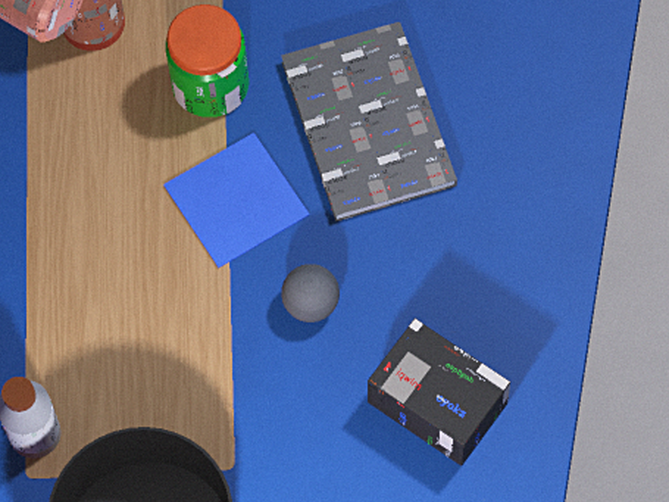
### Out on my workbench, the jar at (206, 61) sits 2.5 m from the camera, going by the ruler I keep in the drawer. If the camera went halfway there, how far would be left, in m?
1.25 m

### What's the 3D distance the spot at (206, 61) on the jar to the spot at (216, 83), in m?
0.03 m

